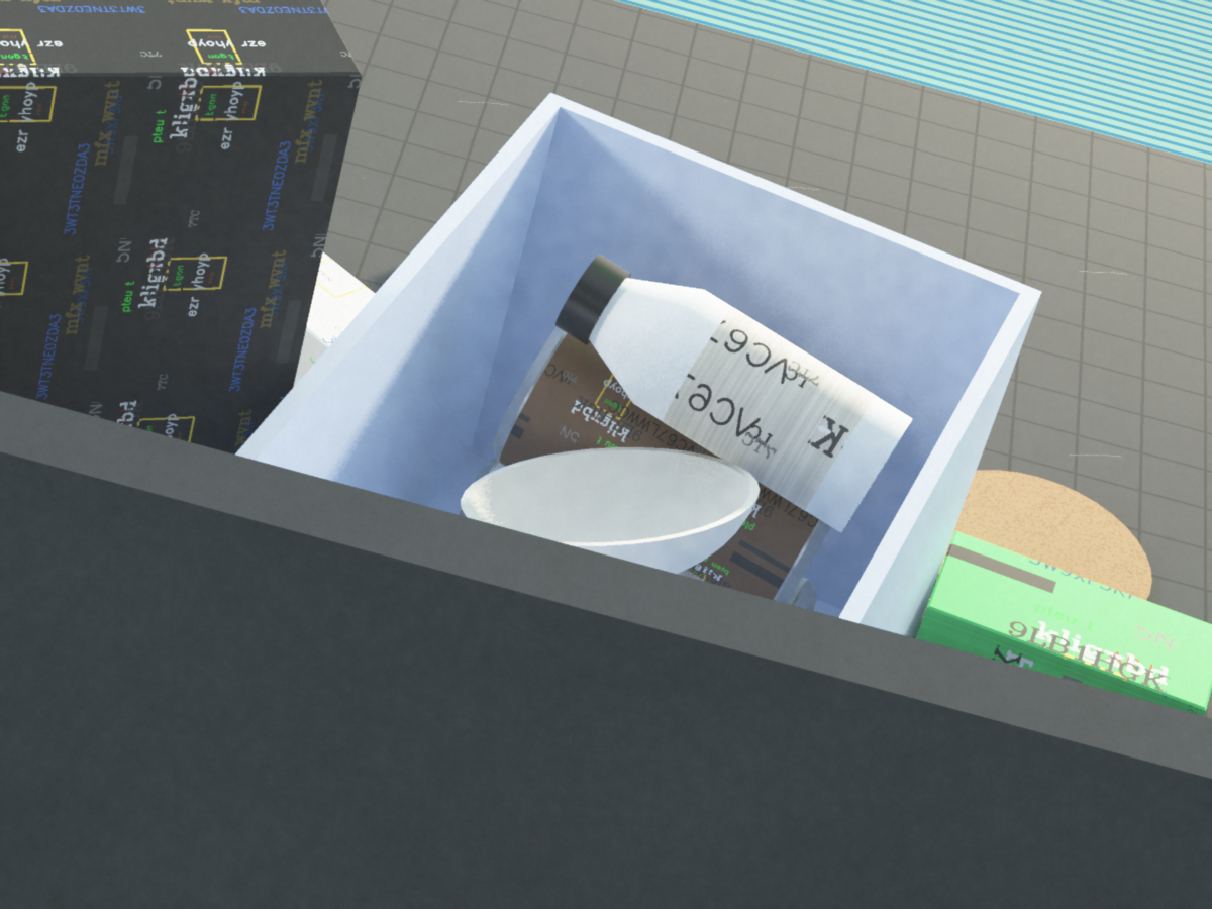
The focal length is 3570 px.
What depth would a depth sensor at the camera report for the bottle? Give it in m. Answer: roughly 1.24 m
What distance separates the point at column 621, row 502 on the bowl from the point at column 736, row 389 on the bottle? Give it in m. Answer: roughly 0.06 m
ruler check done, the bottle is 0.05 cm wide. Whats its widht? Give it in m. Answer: I think there's been a mix-up: it looks like 0.05 m, not 0.05 cm.
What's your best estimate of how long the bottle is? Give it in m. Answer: roughly 0.12 m
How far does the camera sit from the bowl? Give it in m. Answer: roughly 1.27 m
